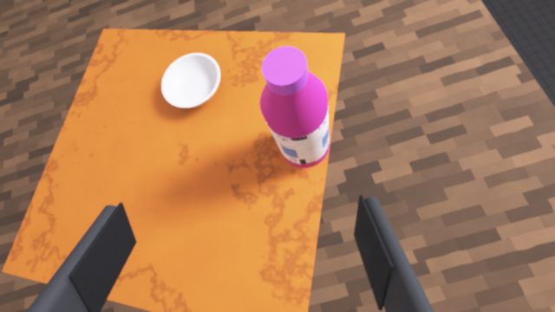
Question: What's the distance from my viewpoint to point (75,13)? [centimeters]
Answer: ~48 cm

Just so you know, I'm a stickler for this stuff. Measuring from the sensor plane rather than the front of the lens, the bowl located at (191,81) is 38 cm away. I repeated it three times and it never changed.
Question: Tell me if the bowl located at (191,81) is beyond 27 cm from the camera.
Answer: Yes

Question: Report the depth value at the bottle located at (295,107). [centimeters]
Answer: ~21 cm

